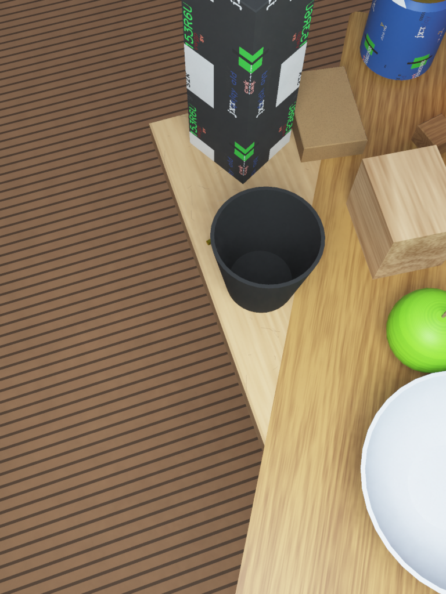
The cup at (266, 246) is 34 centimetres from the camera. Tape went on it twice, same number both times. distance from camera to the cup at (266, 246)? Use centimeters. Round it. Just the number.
34
